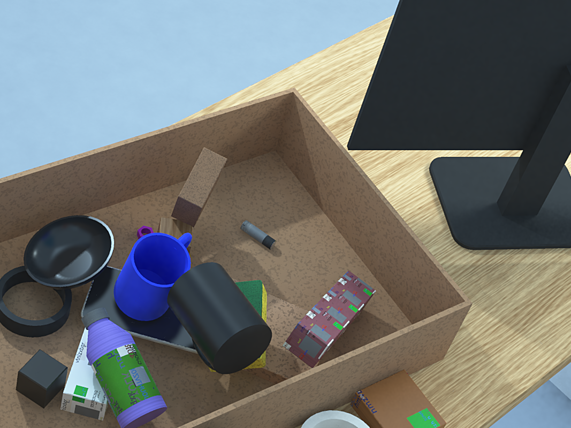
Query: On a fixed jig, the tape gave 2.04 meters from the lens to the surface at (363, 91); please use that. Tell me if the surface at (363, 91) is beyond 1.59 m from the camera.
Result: yes
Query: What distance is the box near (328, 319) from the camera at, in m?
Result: 1.62 m
